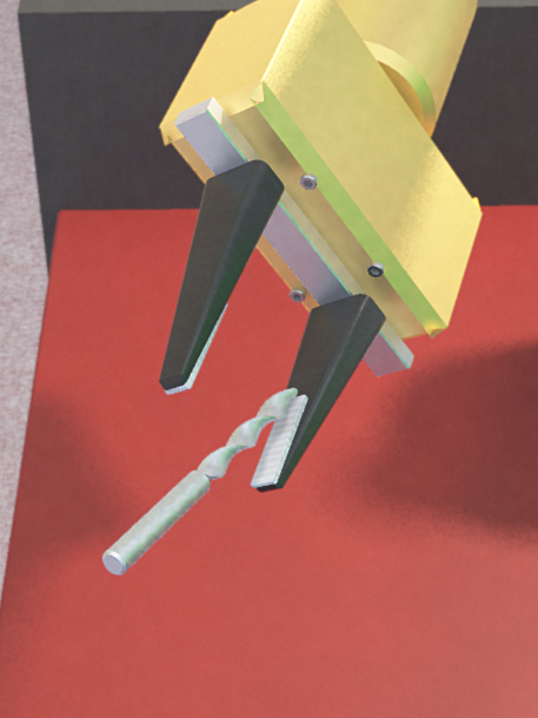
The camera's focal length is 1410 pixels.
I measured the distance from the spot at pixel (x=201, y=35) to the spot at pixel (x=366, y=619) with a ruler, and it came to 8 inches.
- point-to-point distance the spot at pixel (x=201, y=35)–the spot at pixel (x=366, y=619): 8 inches
